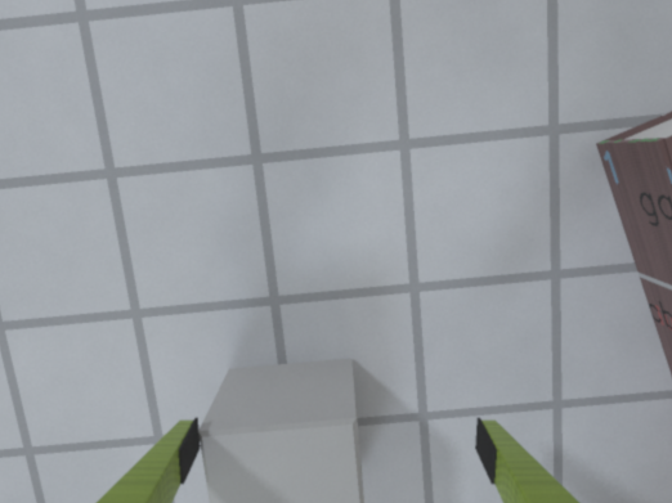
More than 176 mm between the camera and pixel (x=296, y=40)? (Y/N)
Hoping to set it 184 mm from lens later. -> N
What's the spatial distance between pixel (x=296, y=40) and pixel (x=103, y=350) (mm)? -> 114 mm
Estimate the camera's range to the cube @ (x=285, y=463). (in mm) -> 127 mm
